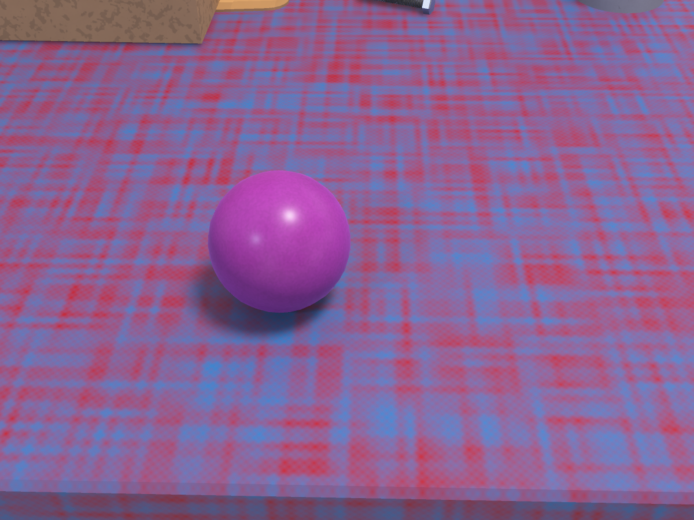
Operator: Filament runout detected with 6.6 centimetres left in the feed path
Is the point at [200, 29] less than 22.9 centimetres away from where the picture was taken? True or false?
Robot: False.
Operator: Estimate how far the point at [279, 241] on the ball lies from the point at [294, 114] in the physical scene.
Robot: 12.2 centimetres.
